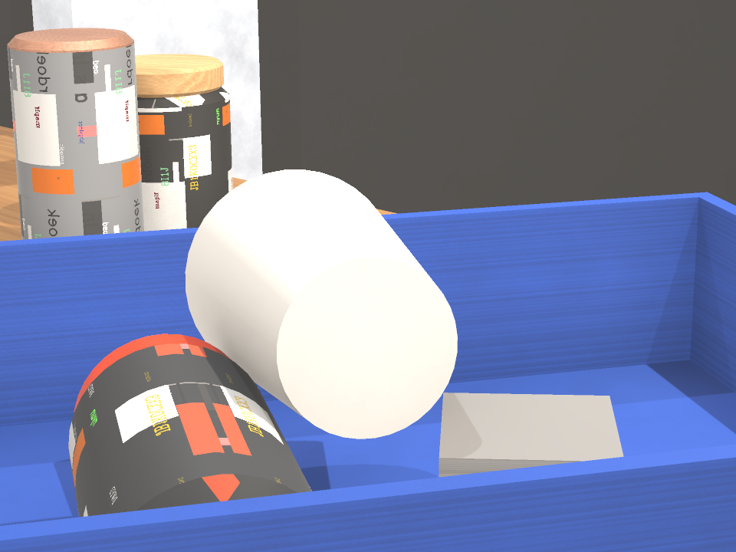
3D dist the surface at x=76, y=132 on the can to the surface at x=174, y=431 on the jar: 15.7 in
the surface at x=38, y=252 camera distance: 22.3 in
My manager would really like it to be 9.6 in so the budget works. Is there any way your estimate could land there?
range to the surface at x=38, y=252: 22.3 in
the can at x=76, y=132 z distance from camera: 30.5 in
